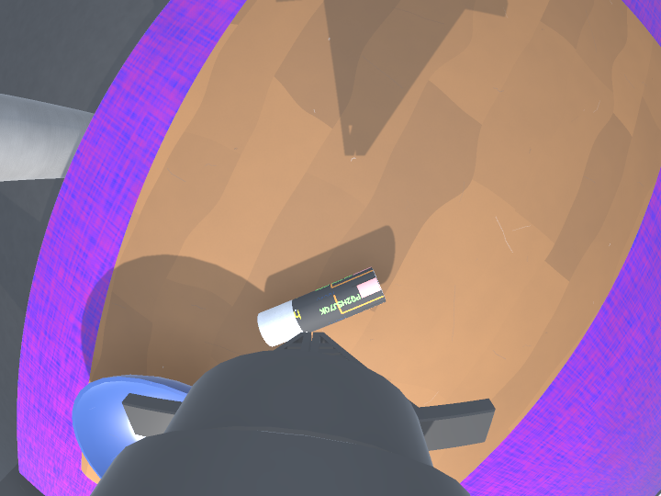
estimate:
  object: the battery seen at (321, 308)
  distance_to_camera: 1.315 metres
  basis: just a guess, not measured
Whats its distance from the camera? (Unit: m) Around 0.17 metres.
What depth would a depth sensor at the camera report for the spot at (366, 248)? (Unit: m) Roughly 0.185 metres from the viewpoint.
